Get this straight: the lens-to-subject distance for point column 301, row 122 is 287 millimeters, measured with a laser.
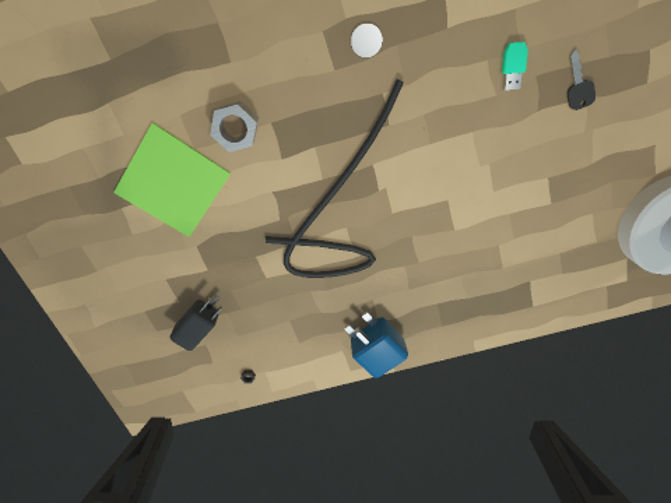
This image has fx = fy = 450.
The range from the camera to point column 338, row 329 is 360 millimeters.
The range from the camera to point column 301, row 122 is 287 millimeters.
